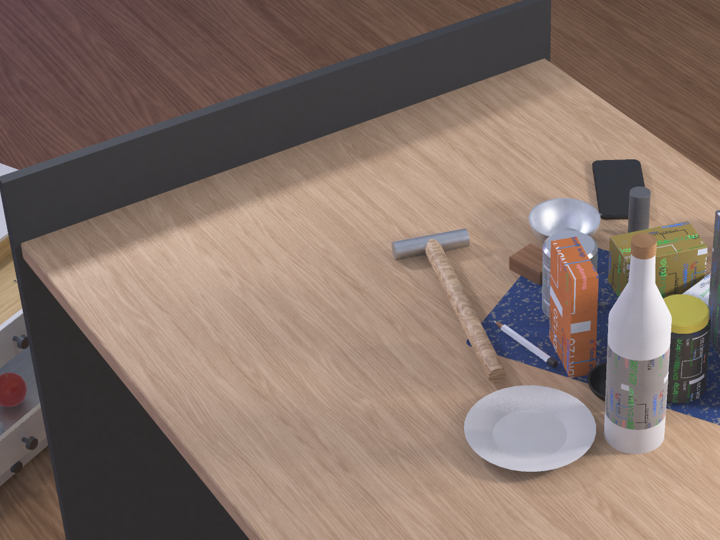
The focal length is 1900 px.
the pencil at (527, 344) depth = 2.55 m
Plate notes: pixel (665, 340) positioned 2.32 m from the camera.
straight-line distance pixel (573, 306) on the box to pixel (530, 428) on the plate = 0.17 m
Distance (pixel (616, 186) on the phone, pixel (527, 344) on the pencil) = 0.42 m
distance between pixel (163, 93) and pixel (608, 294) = 2.61 m
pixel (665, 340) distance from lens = 2.32 m
